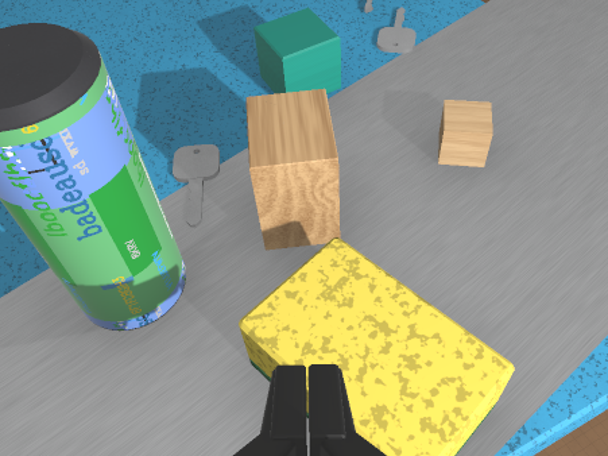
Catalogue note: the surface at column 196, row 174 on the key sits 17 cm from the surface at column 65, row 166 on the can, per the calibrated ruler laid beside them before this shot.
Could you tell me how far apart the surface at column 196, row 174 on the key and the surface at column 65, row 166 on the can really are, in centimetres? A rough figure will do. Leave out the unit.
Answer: 17
